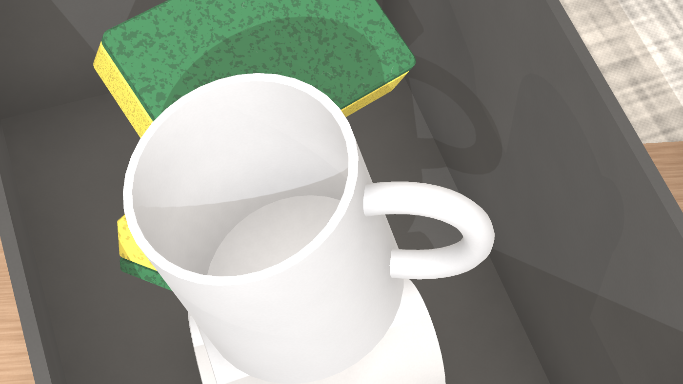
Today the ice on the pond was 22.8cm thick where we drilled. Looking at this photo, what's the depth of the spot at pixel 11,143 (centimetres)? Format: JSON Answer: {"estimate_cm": 63.5}
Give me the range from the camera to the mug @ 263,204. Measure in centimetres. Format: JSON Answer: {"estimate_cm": 49.7}
